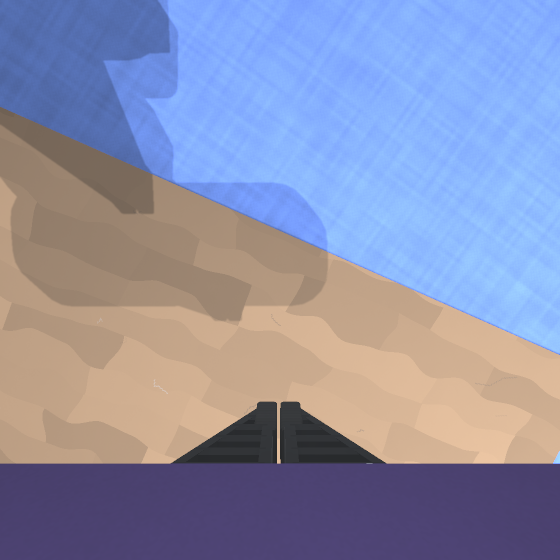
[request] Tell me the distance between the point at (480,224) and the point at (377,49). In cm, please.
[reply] 10.5 cm
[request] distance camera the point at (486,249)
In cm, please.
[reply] 18.1 cm
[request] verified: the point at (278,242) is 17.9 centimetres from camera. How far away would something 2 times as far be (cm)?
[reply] 35.8 cm
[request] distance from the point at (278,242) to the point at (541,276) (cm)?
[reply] 14.5 cm
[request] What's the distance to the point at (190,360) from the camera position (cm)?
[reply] 18.4 cm
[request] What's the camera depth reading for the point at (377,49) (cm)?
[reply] 17.2 cm
